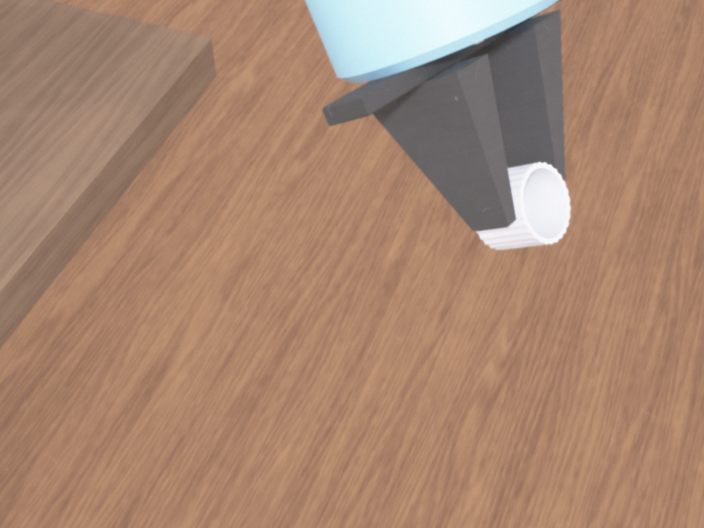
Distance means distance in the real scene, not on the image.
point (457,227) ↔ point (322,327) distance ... 281 mm
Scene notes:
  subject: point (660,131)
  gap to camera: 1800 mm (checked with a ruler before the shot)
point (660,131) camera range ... 1800 mm
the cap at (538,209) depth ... 379 mm
